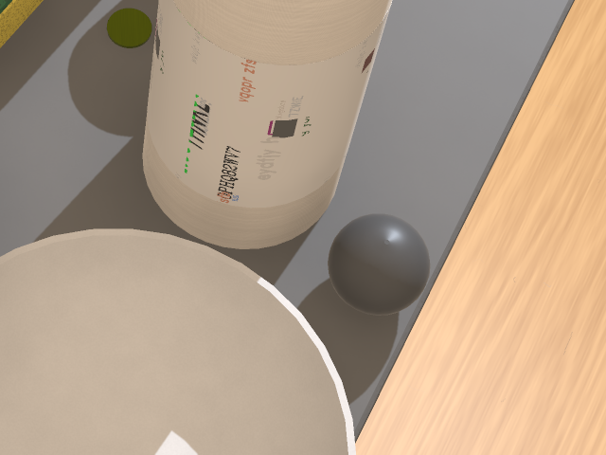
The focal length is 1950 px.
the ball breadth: 4.2 centimeters
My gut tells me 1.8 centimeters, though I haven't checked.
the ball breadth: 4.2 centimeters
